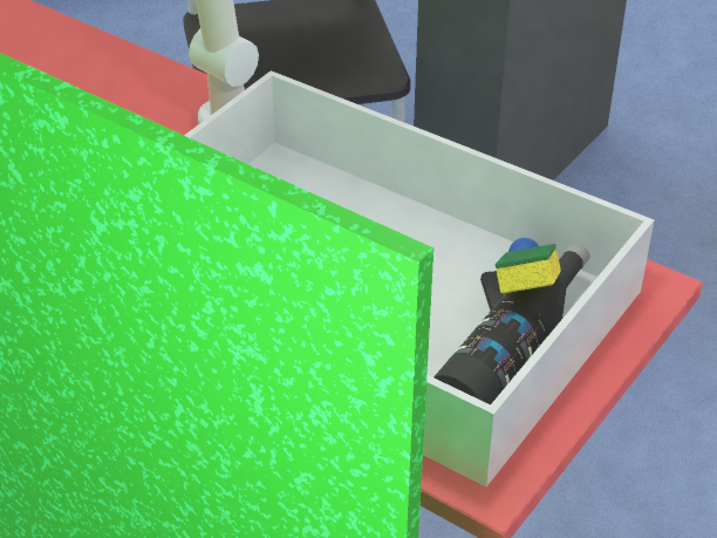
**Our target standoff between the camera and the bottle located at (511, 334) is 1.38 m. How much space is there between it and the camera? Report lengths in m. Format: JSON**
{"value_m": 1.6}

